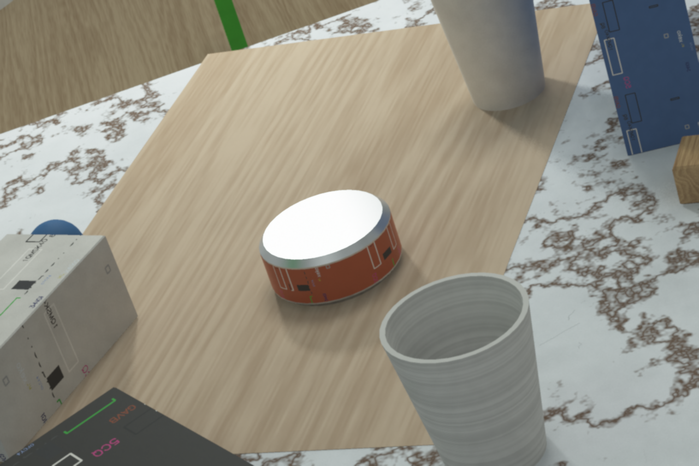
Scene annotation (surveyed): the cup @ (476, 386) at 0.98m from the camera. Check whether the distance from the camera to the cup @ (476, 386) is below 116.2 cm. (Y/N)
Y
